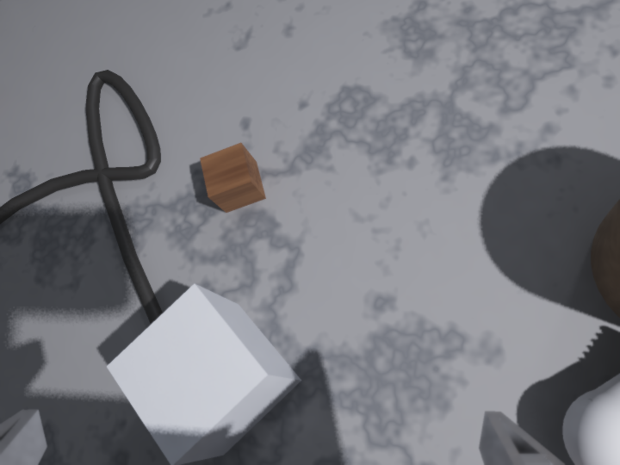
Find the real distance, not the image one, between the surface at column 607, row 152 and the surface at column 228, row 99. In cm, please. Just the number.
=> 17.2
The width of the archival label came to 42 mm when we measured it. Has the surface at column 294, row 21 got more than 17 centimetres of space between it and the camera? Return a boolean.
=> True
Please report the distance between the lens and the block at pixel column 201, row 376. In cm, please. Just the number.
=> 18.2
